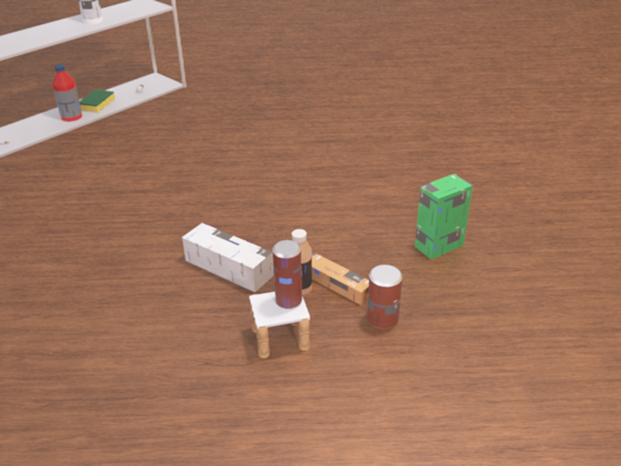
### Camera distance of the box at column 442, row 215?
1.48 m

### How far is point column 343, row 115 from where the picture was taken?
2.17 m

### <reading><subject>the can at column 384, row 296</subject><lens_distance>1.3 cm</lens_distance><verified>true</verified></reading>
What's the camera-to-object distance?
That 1.3 cm doesn't fit this picture. I'd estimate 1.3 m.

